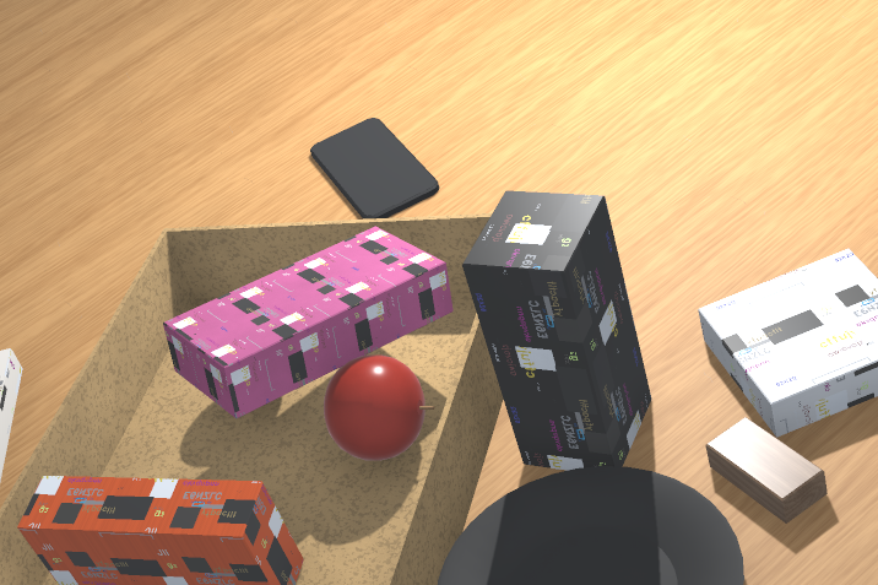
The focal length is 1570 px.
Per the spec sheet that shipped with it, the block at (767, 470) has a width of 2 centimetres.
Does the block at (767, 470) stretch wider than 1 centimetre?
Yes
